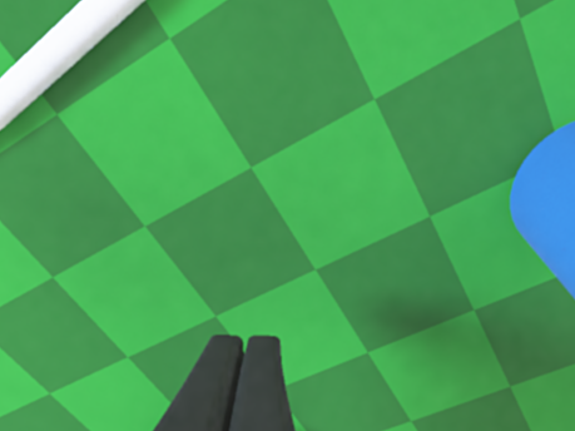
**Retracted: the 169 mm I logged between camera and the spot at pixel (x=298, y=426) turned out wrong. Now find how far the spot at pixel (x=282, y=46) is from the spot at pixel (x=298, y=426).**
about 111 mm

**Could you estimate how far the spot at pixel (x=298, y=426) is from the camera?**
about 148 mm

